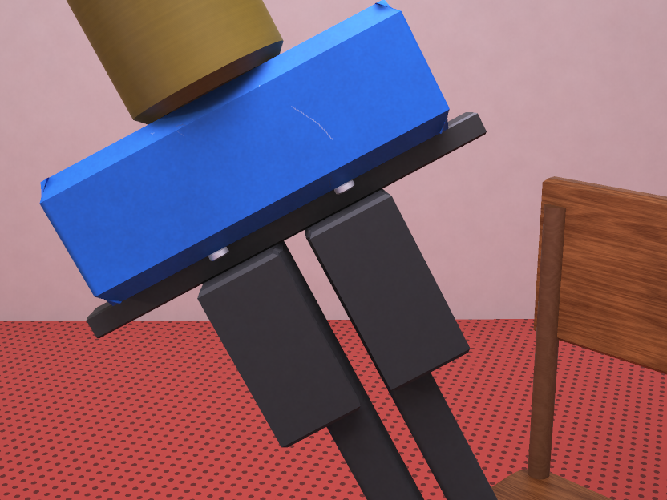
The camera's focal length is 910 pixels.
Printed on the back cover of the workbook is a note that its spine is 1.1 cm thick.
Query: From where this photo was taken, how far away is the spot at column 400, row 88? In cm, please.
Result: 21
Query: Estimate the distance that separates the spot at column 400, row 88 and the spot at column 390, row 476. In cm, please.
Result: 9.6
